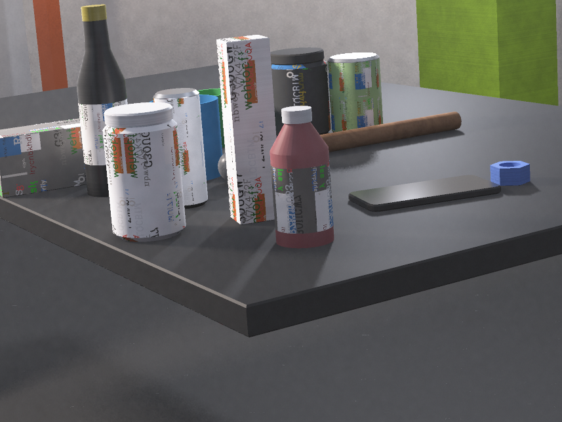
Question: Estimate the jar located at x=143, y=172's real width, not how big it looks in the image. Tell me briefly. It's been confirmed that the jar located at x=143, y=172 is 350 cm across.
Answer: That 350 cm doesn't fit this picture. I'd estimate 8 cm.

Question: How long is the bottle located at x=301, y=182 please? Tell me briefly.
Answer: I make the bottle located at x=301, y=182 about 14 cm.

